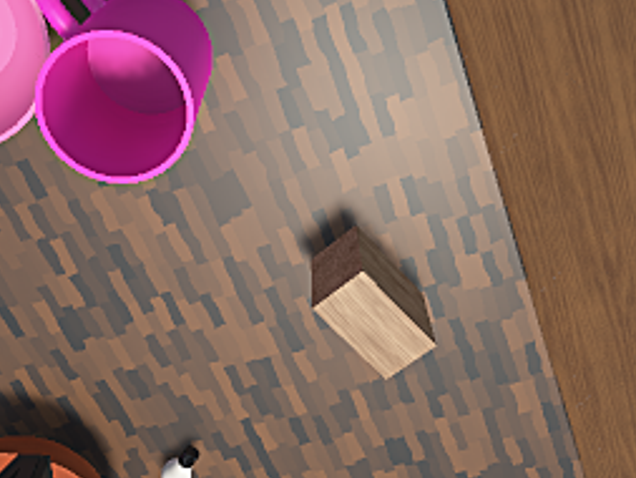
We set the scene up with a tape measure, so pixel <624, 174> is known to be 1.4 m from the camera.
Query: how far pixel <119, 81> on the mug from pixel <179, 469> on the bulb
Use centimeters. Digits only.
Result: 31.8
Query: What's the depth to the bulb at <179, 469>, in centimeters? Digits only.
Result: 64.6
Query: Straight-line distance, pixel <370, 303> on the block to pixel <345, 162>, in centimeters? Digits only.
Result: 9.8
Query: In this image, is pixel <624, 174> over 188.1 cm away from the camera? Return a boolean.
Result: False
